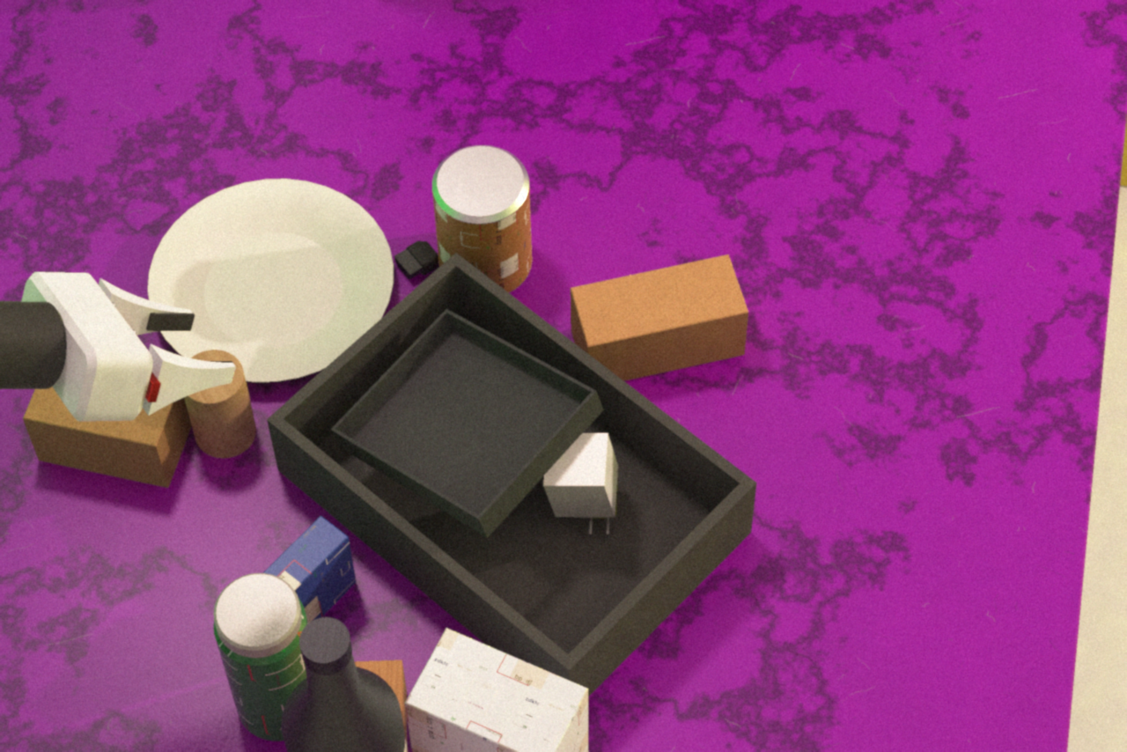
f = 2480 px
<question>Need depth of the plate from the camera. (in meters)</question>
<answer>1.97 metres</answer>
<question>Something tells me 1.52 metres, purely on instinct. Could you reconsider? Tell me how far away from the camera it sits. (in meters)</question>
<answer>1.97 metres</answer>
